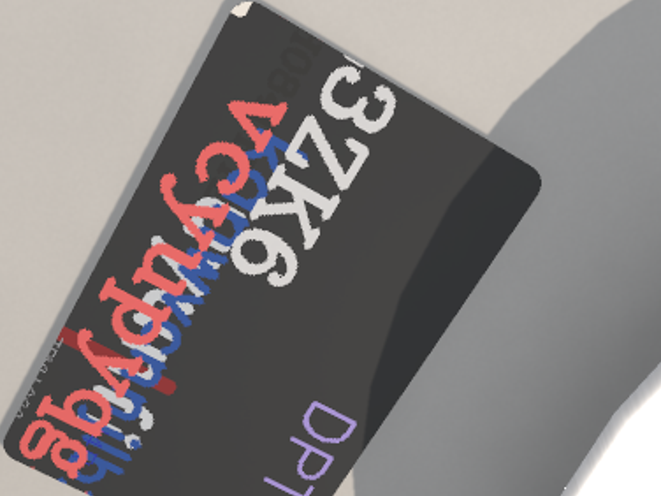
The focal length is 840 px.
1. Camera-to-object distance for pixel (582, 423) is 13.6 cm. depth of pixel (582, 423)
The distance between the lens and pixel (582, 423) is 13.6 cm.
